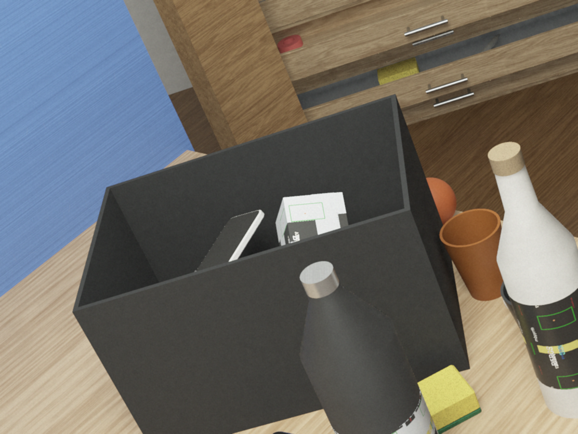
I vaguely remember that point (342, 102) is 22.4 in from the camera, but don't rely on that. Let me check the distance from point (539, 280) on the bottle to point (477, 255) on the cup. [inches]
9.9 in
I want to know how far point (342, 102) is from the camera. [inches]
121.8 in
